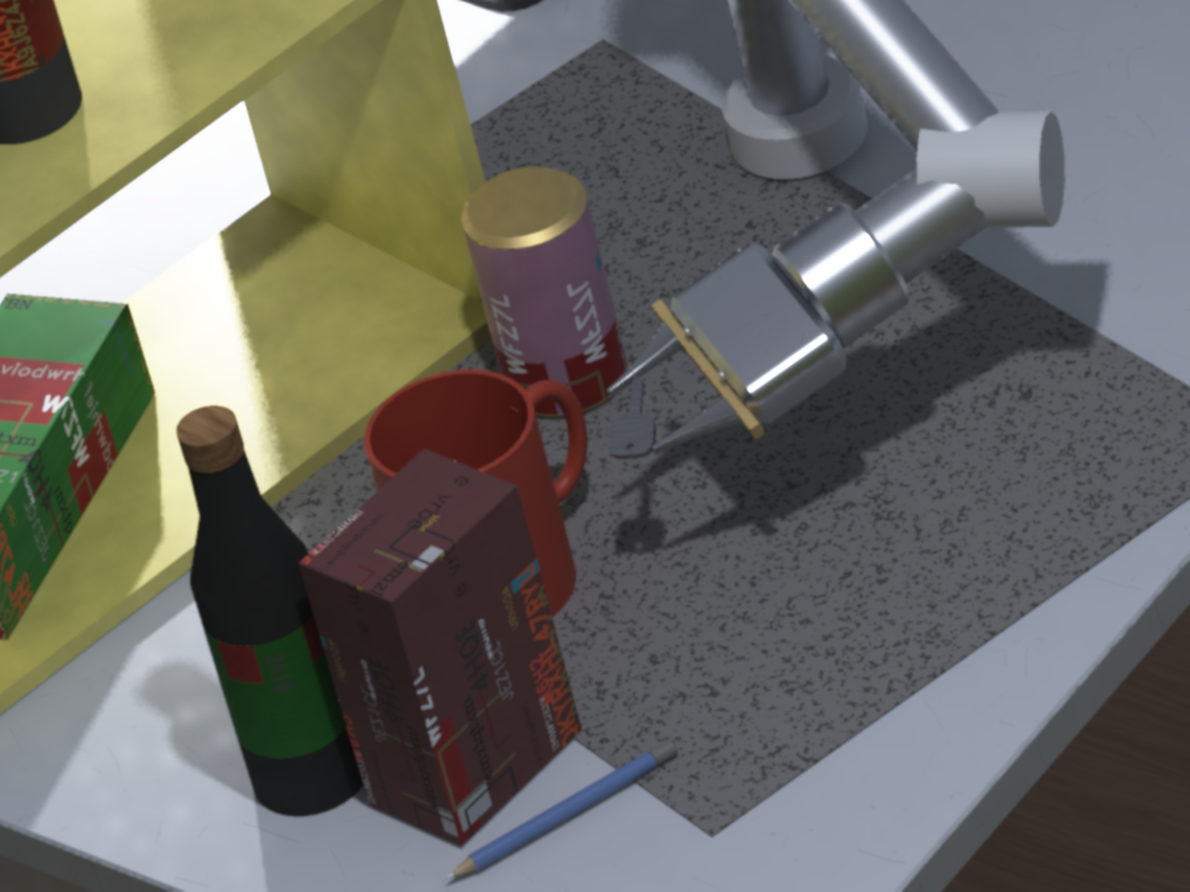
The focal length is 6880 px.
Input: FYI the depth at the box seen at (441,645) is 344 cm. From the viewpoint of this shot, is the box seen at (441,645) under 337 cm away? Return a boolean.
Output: False
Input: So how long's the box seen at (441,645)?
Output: Approximately 18 cm.
